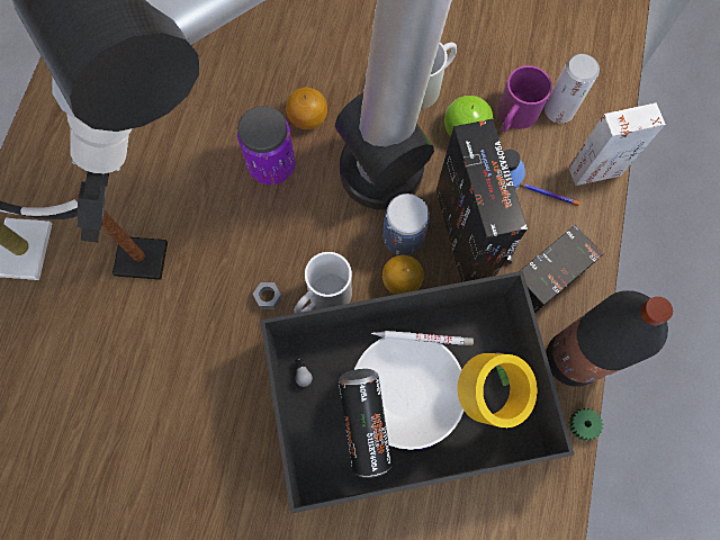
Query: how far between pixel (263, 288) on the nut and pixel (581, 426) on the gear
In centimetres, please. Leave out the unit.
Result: 52.6
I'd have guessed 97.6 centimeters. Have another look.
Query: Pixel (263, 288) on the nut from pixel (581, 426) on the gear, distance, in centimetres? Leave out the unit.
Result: 52.6
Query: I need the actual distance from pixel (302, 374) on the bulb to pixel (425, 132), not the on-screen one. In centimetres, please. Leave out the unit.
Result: 46.9
